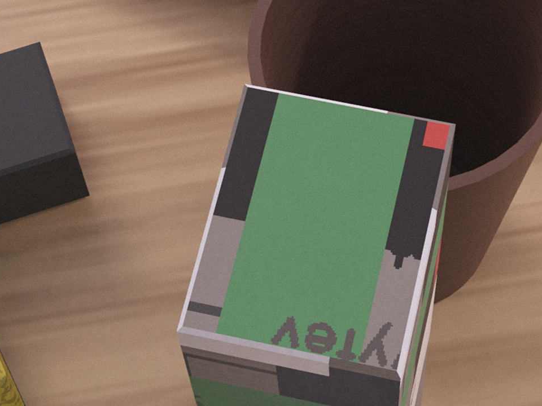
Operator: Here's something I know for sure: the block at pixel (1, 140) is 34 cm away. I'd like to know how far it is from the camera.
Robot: 34 cm
